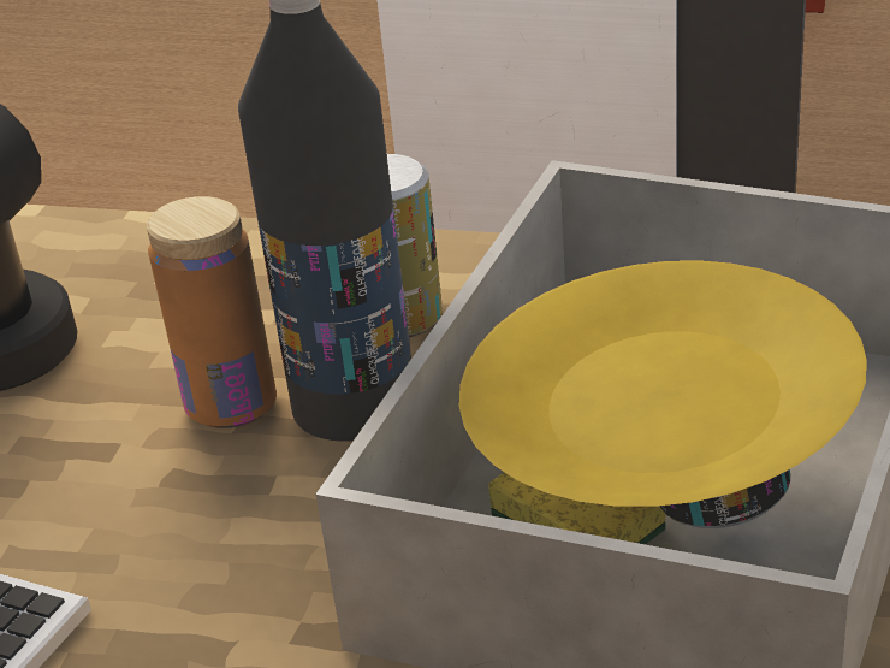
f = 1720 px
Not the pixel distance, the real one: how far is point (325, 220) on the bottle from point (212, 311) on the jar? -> Roughly 11.3 centimetres.
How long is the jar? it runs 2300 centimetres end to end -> About 15.8 centimetres, going by the photo. Is 2300 centimetres a typo?
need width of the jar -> Roughly 6.3 centimetres.
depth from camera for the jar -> Roughly 113.5 centimetres.
